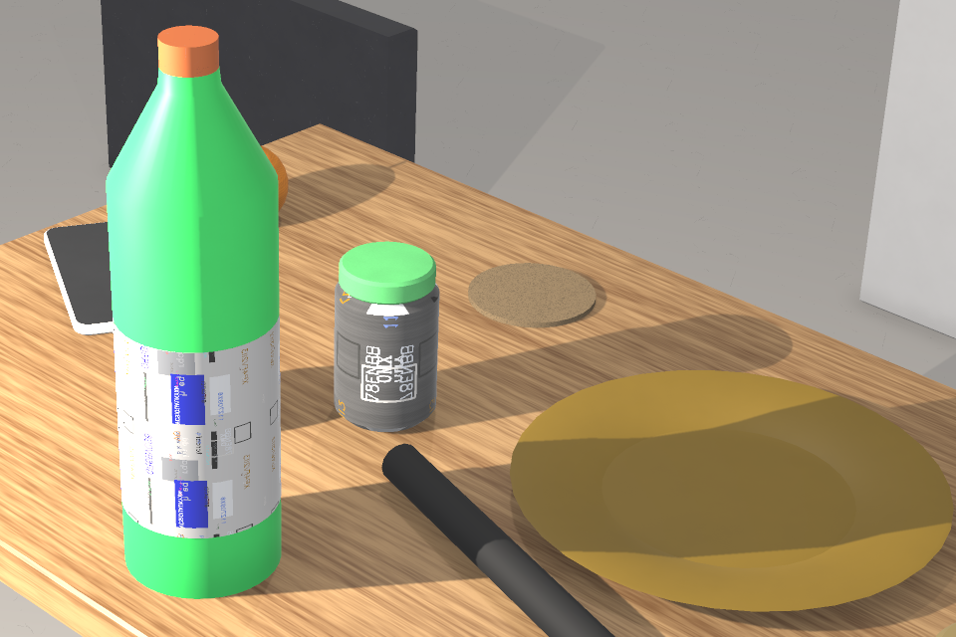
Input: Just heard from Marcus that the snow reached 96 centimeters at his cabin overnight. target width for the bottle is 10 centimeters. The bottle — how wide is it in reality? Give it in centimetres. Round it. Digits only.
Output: 9
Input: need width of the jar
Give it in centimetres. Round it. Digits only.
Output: 6
